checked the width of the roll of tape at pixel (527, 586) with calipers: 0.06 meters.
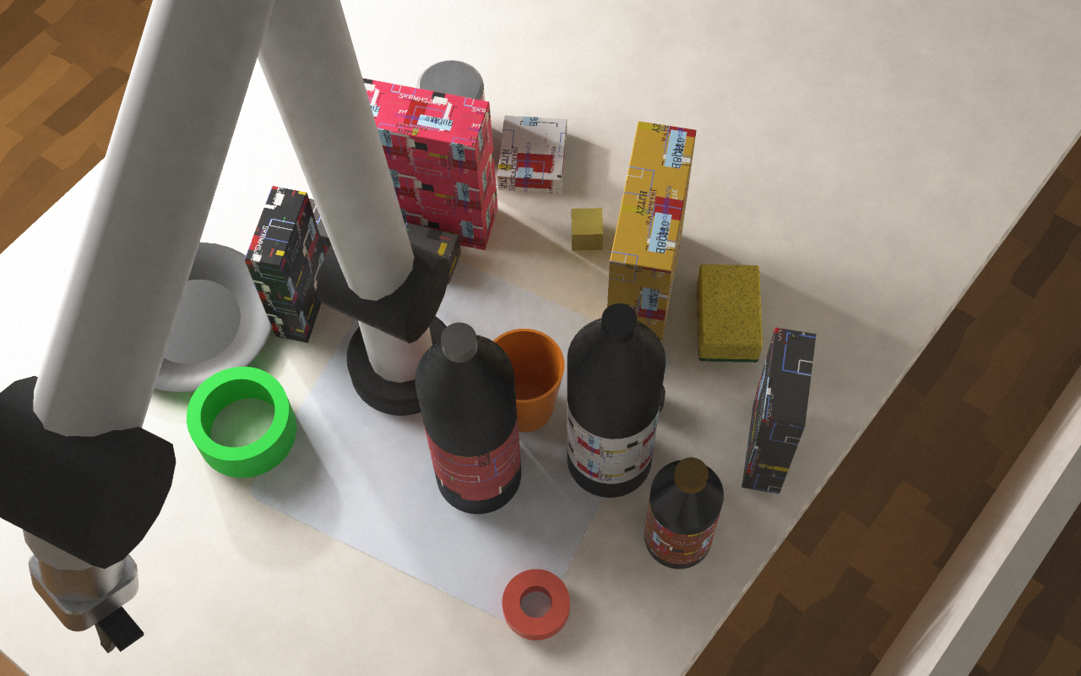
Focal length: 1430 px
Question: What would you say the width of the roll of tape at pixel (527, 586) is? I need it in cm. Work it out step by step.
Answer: True size ≈ 6.0 cm, as given
So the width is 6.0 cm.
